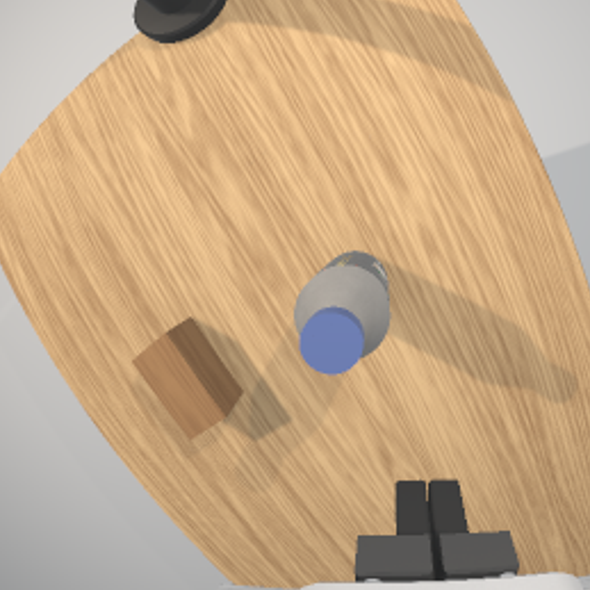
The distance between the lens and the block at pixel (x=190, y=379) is 0.36 metres.
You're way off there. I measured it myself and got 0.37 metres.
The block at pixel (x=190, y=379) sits 0.37 metres from the camera.
